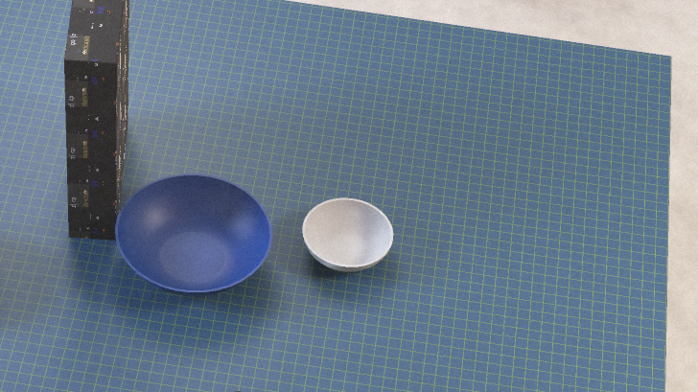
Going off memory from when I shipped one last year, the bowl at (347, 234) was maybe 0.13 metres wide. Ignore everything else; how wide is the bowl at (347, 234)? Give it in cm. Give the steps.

Depth ≈ 230.6 cm
Edge pixels: (303, 235), (392, 235)
Size in the image = 392 - 303 = 89 px
Focal length ≈ 1910 px
Real size = depth · size in the image / focal length = 230.6 · 89 / 1910 = 10.7 cm
